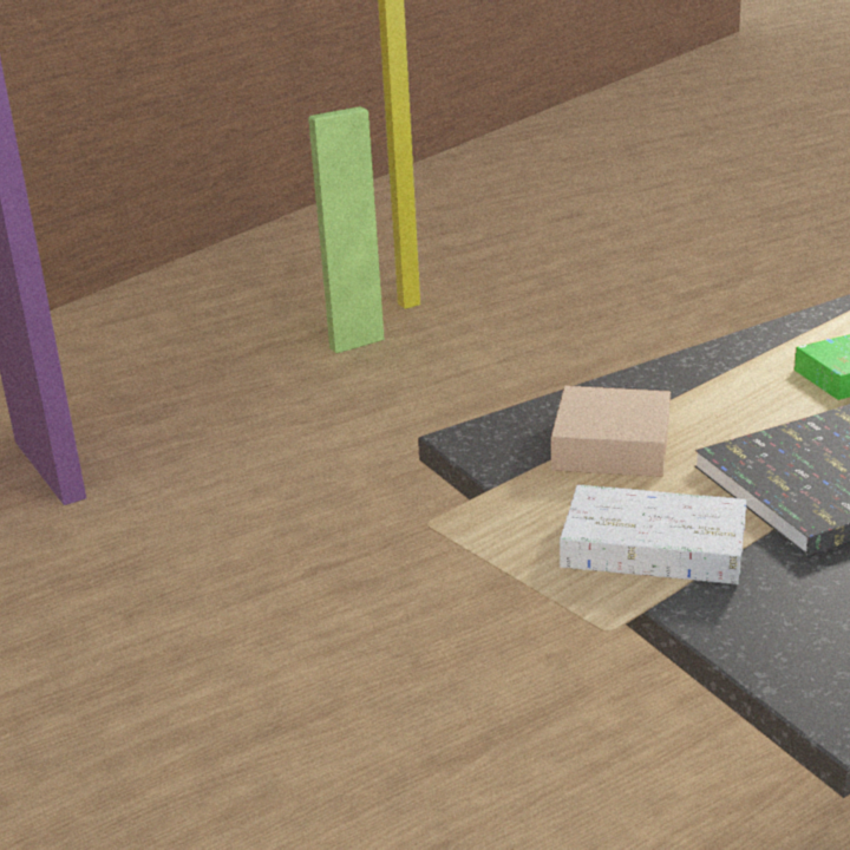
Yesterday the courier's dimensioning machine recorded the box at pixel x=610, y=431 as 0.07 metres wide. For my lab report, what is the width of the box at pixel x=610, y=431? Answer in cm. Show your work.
Real span = 7.0 cm (given)
Answer: 7.0 cm
